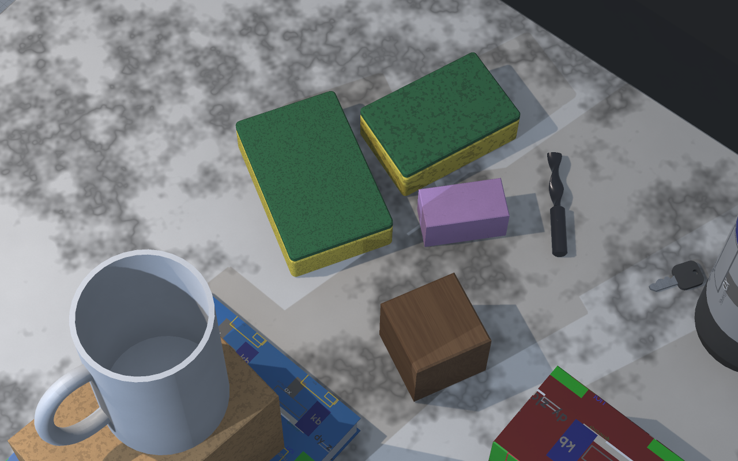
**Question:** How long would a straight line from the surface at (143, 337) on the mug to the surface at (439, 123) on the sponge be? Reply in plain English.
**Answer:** Straight line: 28.1 cm.

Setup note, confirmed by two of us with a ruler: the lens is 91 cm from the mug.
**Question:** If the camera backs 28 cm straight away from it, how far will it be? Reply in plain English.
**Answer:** Going by the figure you gave, it's 119 cm.

